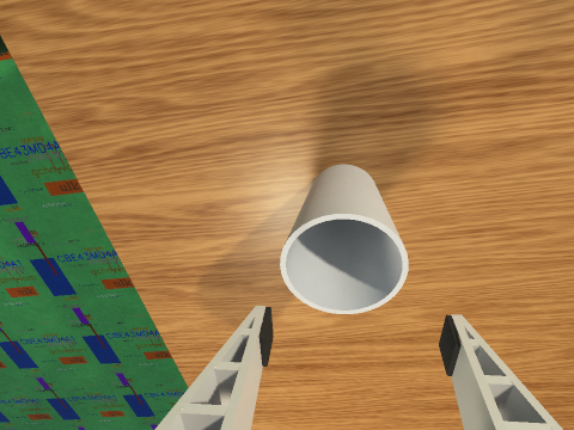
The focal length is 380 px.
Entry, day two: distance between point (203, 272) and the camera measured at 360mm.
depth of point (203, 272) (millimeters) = 360
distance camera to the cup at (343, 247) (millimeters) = 282
